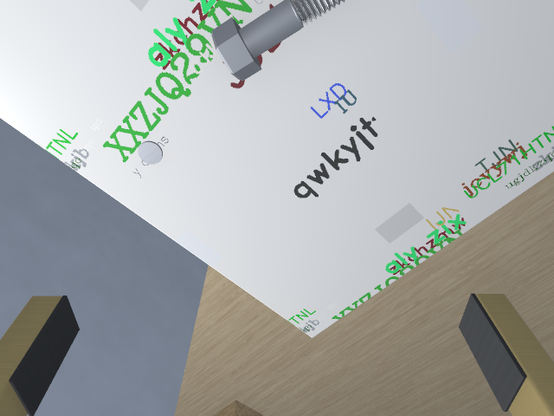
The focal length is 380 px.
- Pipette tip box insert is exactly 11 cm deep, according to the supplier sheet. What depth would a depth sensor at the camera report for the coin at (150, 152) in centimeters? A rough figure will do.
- 30 cm.
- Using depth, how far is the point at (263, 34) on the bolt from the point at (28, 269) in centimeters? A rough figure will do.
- 48 cm.
